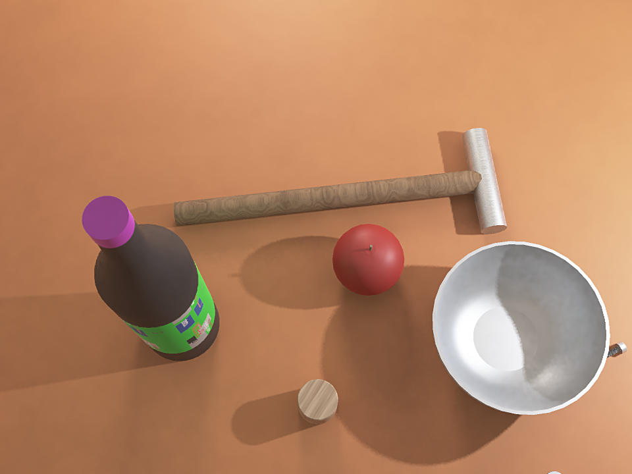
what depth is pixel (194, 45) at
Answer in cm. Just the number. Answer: 88.7
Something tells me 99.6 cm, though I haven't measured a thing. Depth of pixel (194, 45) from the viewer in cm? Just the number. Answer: 88.7
